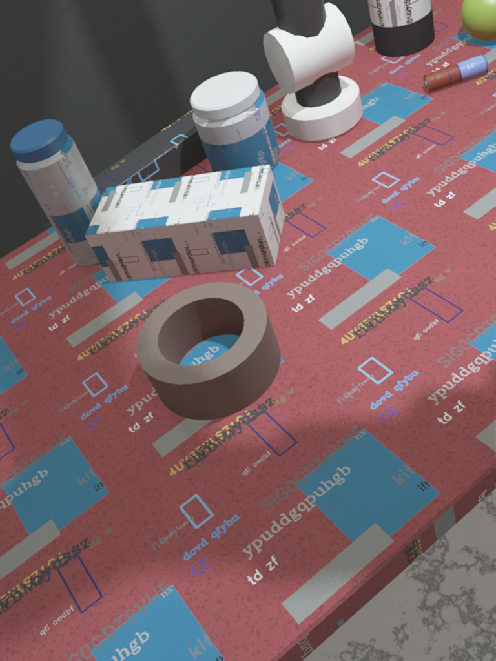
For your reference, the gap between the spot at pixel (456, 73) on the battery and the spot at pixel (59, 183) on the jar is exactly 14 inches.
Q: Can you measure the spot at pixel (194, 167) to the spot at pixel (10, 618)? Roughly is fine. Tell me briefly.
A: Straight line: 17 inches.
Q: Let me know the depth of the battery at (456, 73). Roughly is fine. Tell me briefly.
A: 25 inches from the camera.
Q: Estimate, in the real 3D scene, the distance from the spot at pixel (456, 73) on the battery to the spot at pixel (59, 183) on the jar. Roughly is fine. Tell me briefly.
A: Straight line: 14 inches.
